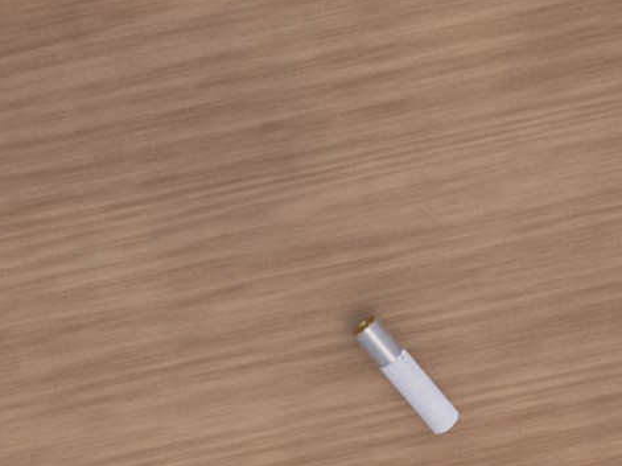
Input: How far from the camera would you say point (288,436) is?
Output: 0.223 metres.
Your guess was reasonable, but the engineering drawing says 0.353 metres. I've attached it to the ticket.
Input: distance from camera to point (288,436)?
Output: 0.353 metres.
